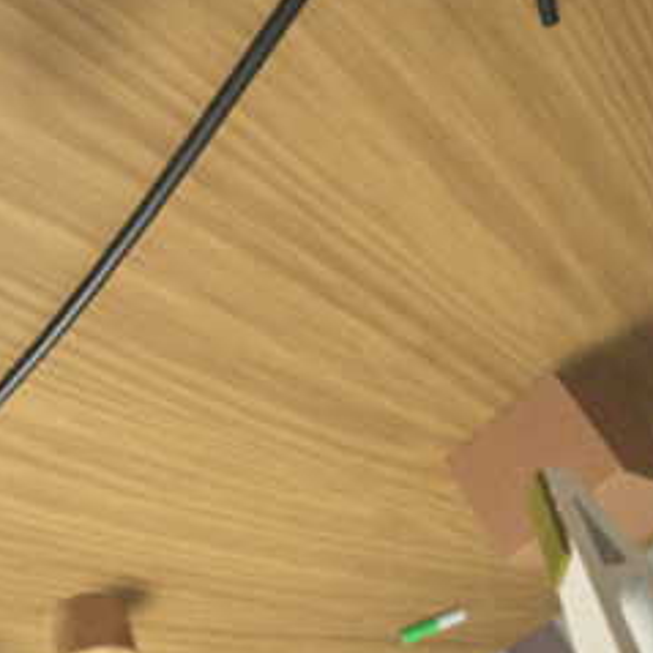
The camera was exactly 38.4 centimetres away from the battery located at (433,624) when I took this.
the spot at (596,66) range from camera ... 16 centimetres
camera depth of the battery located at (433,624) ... 38.4 centimetres
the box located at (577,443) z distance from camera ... 23 centimetres
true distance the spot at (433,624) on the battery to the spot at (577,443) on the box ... 19.5 centimetres
